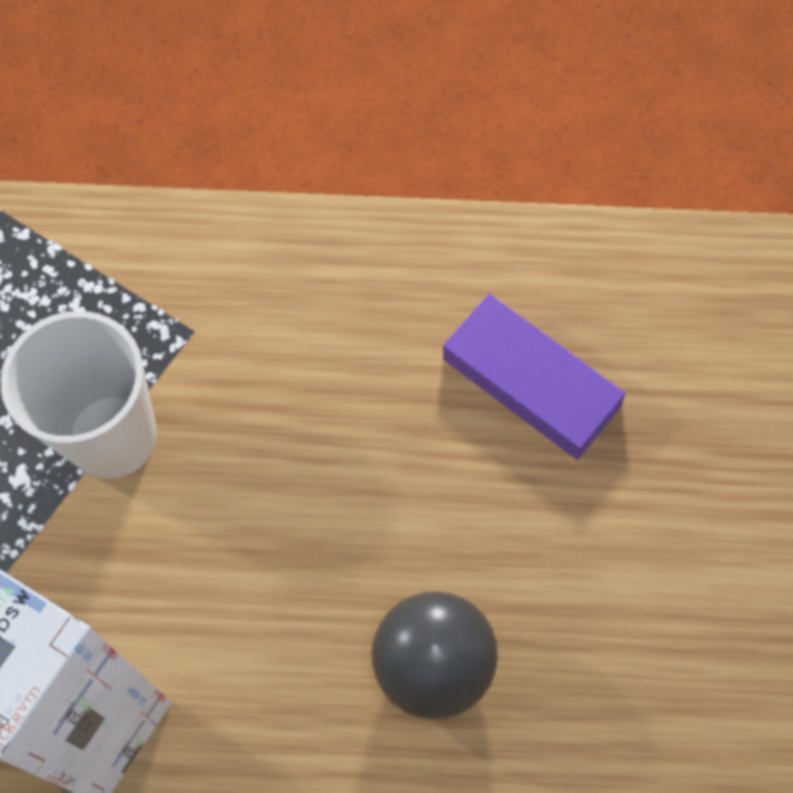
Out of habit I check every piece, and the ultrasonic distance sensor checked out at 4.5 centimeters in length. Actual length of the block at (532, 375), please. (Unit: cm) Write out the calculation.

Distance ≈ 84.4 cm
Edge pixels: (463, 323), (603, 428)
Apparent size = √((603 − 463)² + (428 − 323)²) = 175 px
Focal length ≈ 1480 px
True size = distance × apparent size / focal length = 84.4 × 175 / 1480 = 10.0 cm
